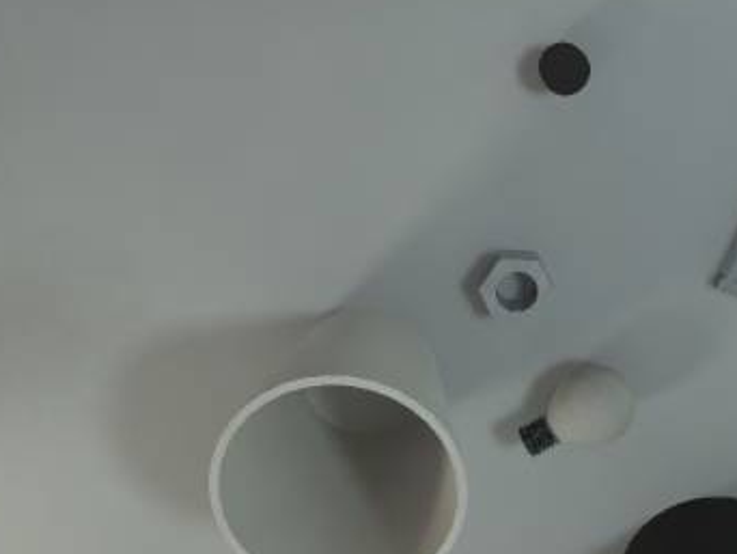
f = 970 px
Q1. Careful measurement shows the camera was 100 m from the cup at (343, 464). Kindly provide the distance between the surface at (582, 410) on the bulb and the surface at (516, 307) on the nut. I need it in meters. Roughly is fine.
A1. Straight line: 0.05 m.

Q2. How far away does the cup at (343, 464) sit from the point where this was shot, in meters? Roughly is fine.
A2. 100 m can't be right. It looks like about 0.38 m.

